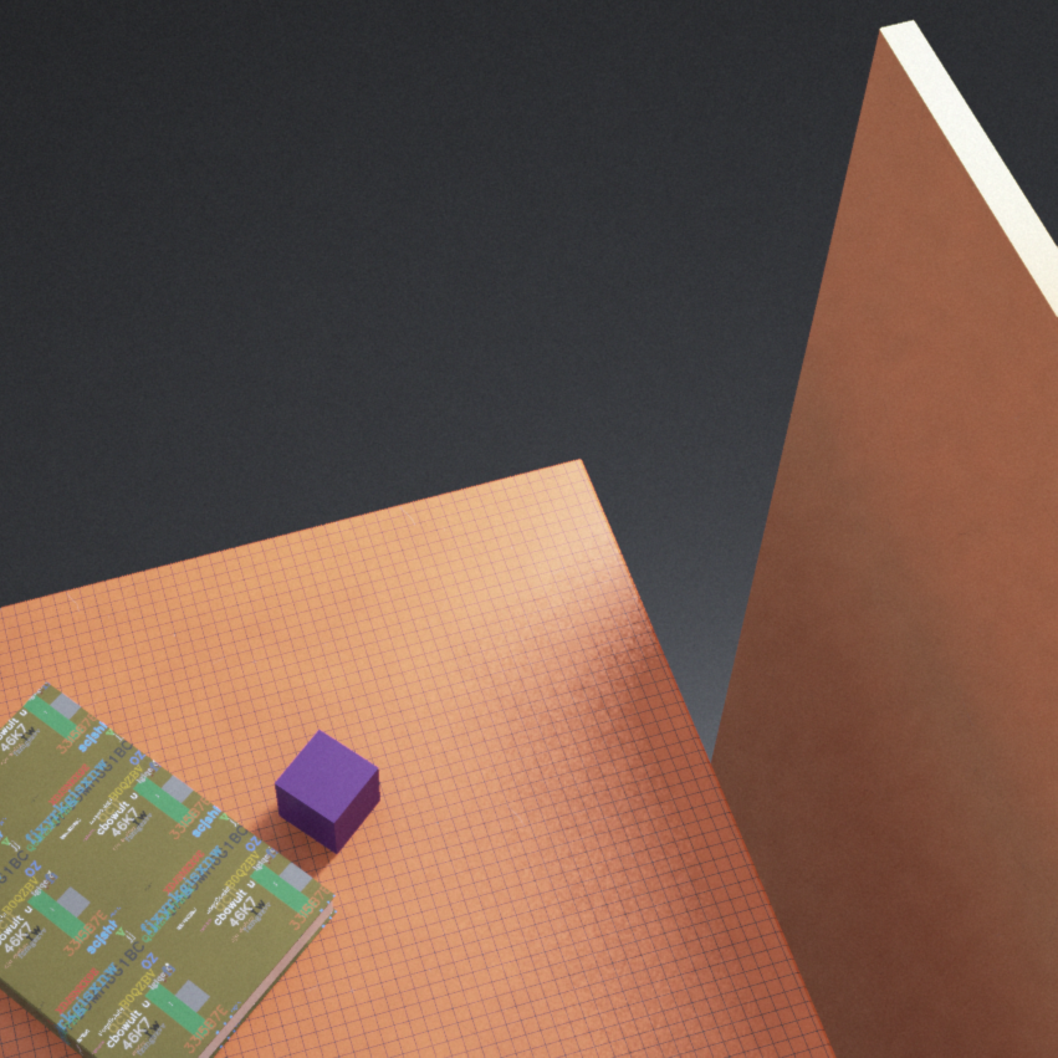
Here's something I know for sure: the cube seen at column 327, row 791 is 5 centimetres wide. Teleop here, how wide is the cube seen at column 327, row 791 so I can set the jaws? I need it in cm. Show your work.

Actual span = 5.0 cm (from the question)
No estimate is needed, so the answer is 5.0 cm.
